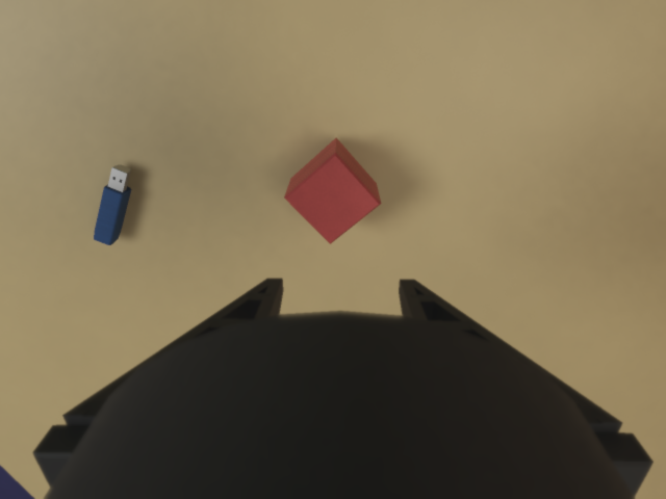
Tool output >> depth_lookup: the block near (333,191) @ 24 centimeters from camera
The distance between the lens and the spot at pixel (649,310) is 32 centimeters.
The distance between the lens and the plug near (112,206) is 28 centimeters.
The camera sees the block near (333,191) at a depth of 24 centimeters.
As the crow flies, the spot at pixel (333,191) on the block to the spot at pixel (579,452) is 20 centimeters.
